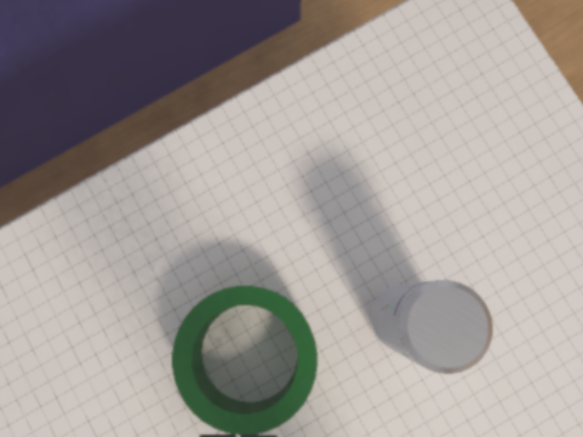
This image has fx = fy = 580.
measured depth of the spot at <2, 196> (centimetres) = 116.6
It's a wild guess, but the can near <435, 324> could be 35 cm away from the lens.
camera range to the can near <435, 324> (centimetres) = 32.9
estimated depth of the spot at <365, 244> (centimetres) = 46.9
